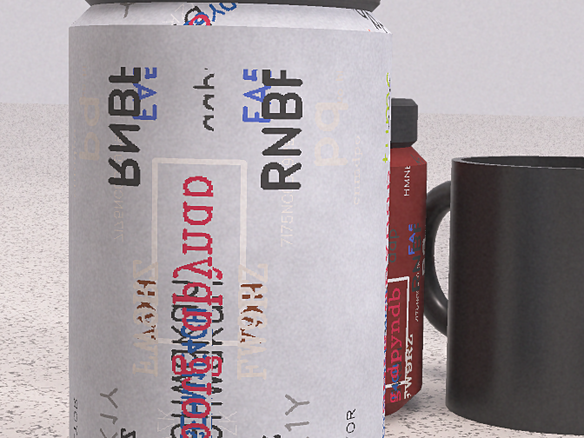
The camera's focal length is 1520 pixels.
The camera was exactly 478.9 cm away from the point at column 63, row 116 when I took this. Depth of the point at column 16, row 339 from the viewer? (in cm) 73.6
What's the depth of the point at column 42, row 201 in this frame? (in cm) 155.1
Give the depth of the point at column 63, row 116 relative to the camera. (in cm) 478.9
